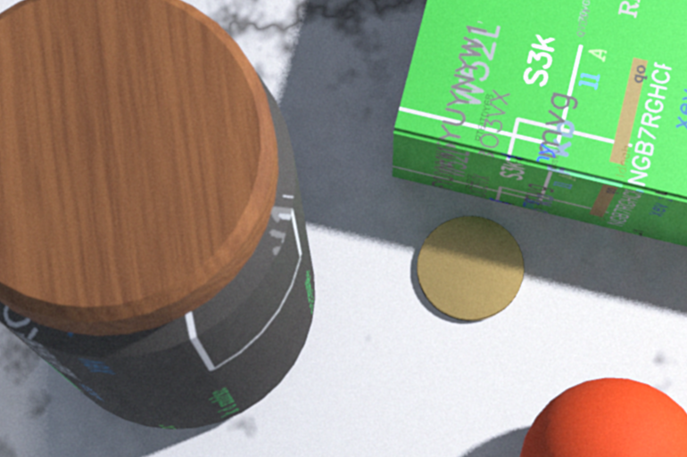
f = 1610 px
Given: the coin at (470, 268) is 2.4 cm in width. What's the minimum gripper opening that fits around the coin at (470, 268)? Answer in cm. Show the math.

True size = 2.4 cm (from the question)
Answer: 2.4 cm
